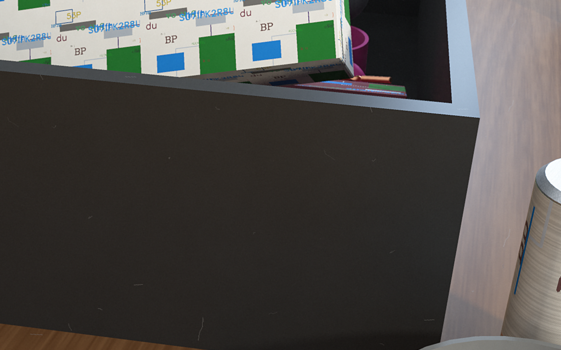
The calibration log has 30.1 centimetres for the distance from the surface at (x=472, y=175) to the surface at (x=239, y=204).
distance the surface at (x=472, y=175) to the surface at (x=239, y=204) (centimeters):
30.1
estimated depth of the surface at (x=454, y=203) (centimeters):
43.5
